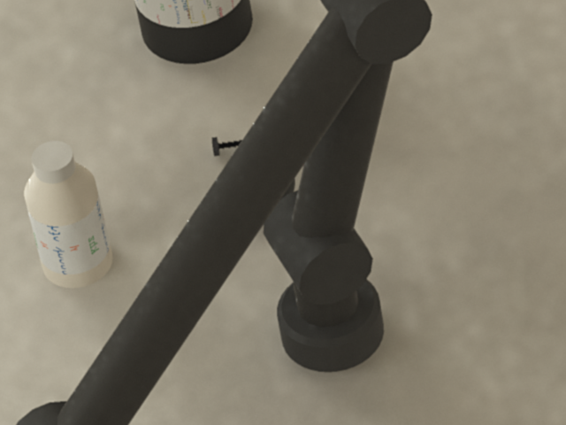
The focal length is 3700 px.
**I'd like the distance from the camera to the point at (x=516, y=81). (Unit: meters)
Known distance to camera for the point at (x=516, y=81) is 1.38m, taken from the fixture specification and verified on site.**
1.38m

